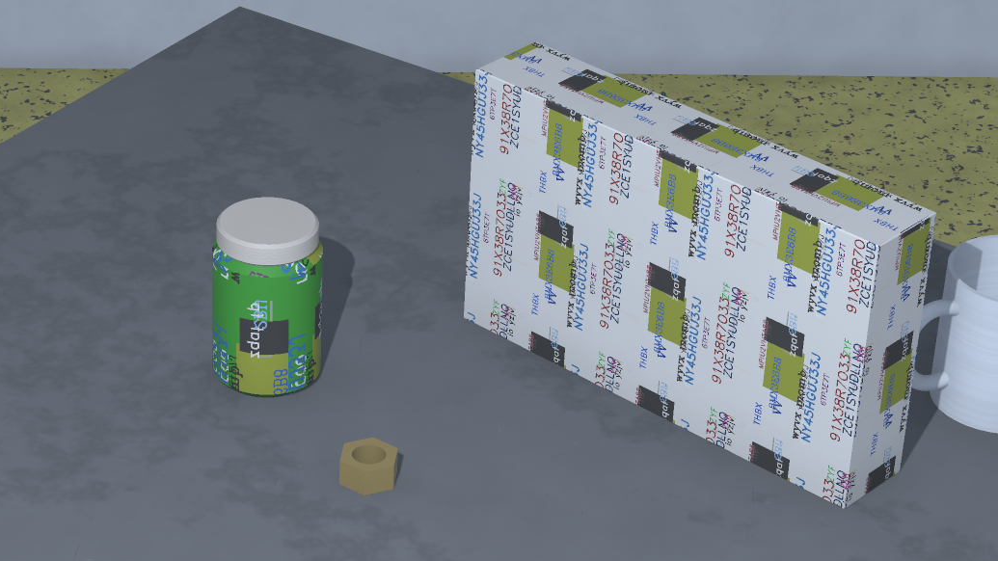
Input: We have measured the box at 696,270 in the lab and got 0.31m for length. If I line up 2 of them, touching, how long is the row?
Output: 0.62m.
